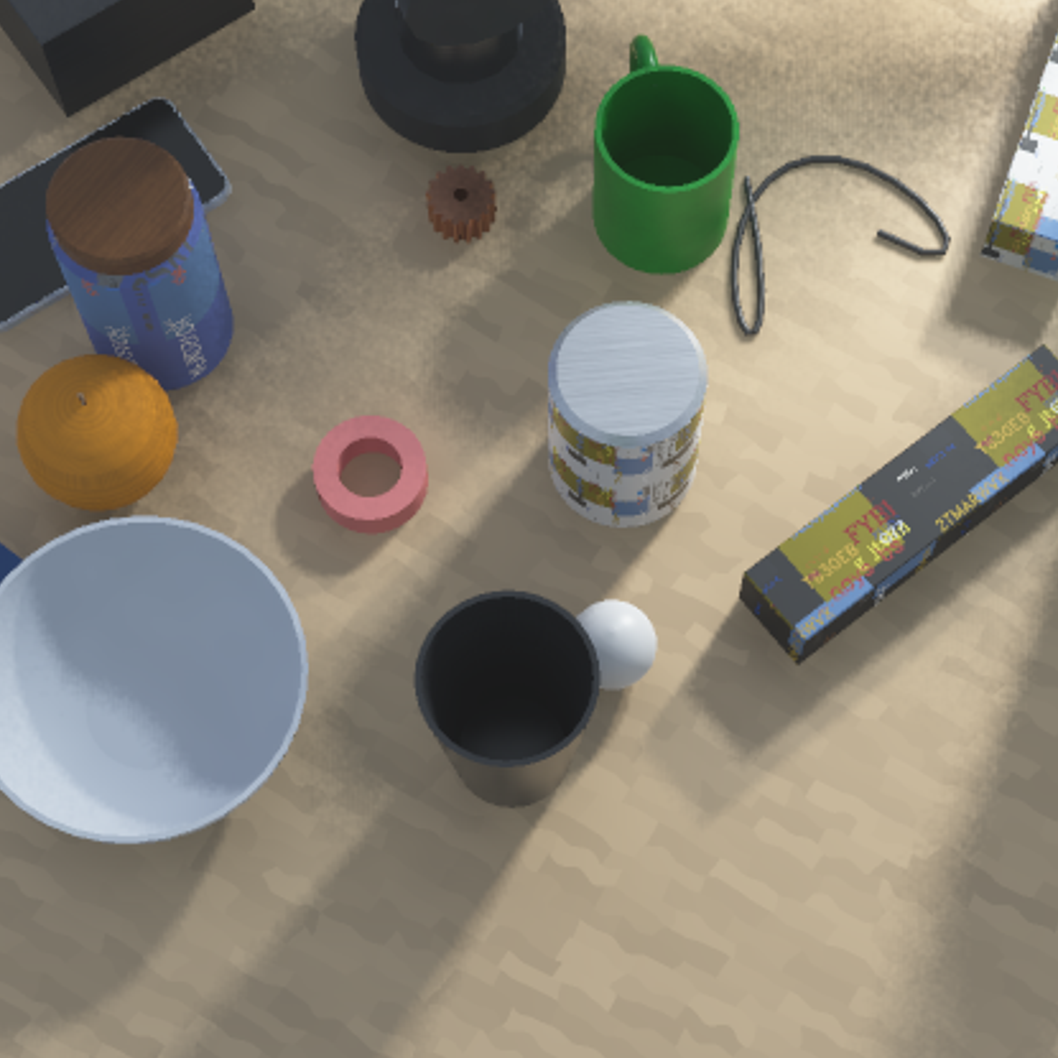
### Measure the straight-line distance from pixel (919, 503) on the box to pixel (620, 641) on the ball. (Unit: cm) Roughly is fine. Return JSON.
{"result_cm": 16}

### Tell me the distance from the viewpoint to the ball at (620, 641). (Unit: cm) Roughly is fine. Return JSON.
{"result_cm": 117}

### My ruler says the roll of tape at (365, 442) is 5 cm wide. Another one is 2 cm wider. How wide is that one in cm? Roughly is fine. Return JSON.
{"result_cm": 7}

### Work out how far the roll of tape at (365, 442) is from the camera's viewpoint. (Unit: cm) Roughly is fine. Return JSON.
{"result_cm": 112}

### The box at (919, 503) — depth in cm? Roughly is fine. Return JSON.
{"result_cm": 110}

